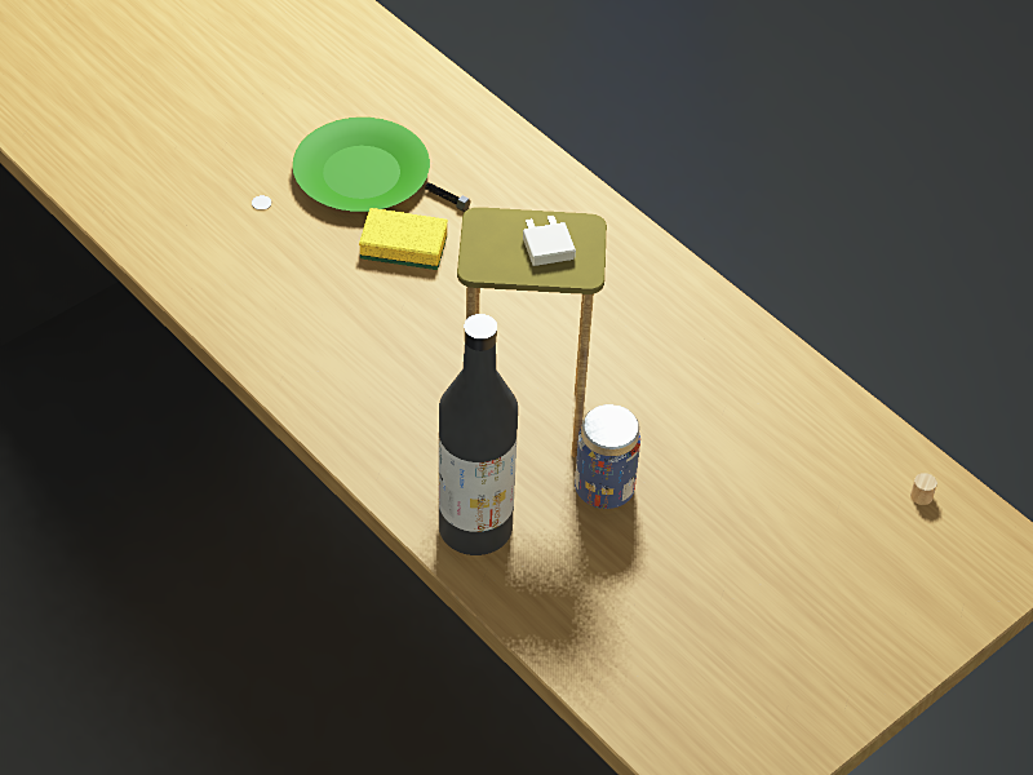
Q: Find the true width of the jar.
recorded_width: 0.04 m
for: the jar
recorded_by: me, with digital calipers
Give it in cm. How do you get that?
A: Real size ≈ 4.0 cm (as stated)
No estimate is needed, so the answer is 4.0 cm.
